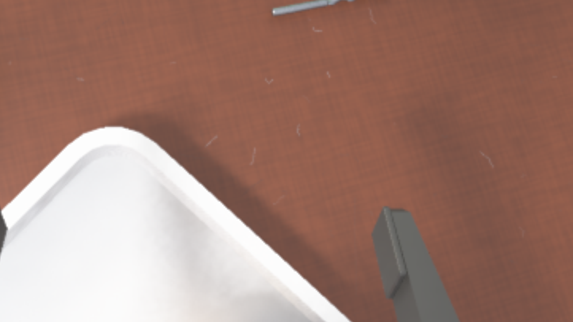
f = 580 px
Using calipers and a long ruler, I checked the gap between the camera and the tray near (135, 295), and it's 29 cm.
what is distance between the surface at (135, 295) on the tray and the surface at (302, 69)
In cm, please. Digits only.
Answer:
15.7
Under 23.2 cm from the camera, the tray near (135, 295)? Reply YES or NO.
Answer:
NO.
